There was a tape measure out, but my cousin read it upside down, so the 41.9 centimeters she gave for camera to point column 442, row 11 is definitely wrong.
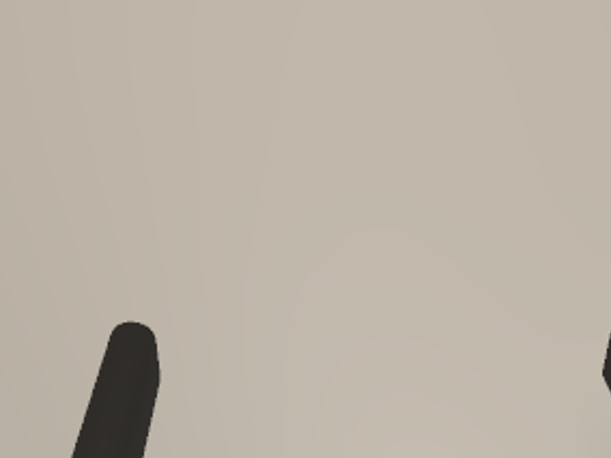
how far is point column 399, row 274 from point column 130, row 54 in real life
Approximately 15.5 centimeters
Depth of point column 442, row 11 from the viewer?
Approximately 32.7 centimeters
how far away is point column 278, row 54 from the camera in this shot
Approximately 33.8 centimeters
